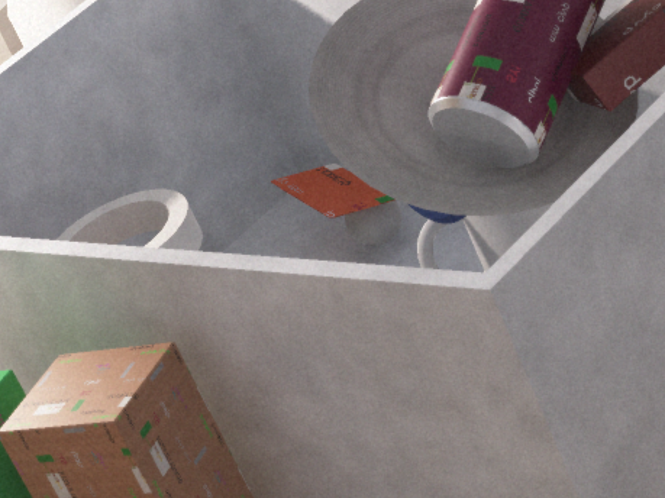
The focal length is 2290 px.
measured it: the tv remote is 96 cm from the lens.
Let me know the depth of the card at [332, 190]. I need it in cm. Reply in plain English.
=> About 160.1 cm from the camera.
